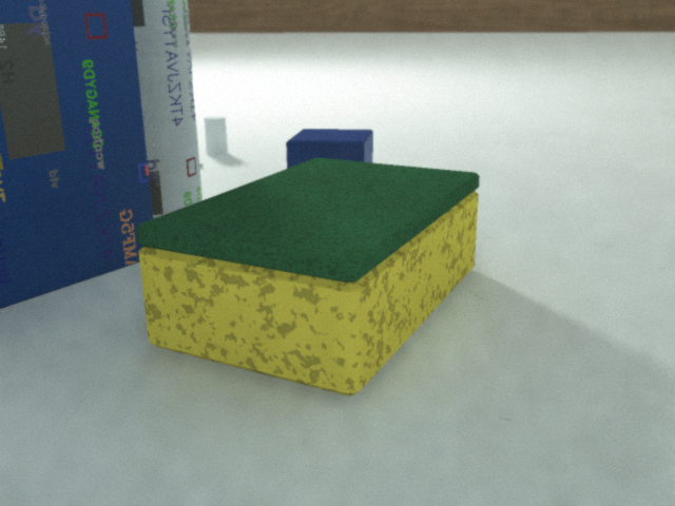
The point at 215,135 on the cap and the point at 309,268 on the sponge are 33.6 centimetres apart.
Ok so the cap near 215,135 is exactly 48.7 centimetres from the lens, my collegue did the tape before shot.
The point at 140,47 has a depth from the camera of 30.4 centimetres.
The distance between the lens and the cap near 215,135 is 48.7 centimetres.
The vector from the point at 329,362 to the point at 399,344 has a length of 3.1 centimetres.
